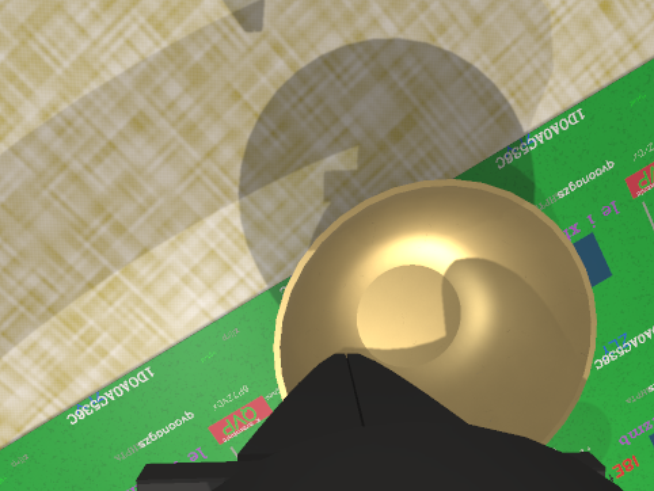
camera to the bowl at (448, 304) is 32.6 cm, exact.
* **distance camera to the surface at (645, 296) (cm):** 34.6
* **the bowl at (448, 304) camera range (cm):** 32.6
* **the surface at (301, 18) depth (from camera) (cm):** 29.9
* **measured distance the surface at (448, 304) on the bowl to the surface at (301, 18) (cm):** 22.9
